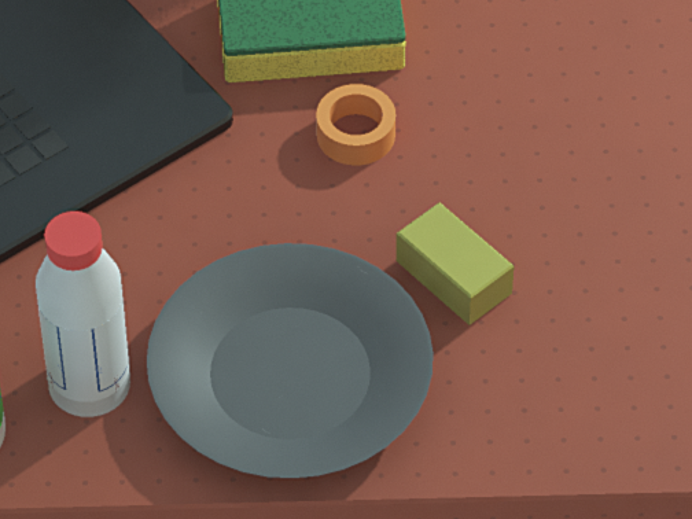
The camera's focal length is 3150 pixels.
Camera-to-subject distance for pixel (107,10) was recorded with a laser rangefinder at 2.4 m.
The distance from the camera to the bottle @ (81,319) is 2.1 m.
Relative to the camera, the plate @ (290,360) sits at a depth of 2.2 m.
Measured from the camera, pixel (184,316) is 2.2 m away.
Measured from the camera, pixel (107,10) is 2.4 m away.
